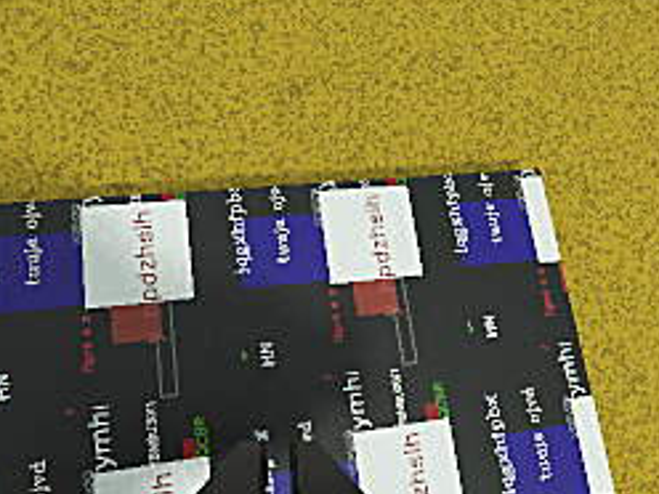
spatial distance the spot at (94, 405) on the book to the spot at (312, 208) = 80 millimetres
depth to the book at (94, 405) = 171 millimetres
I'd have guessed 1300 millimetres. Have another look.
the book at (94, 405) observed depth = 171 millimetres
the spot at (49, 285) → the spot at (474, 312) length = 122 millimetres
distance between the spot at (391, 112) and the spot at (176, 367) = 109 millimetres
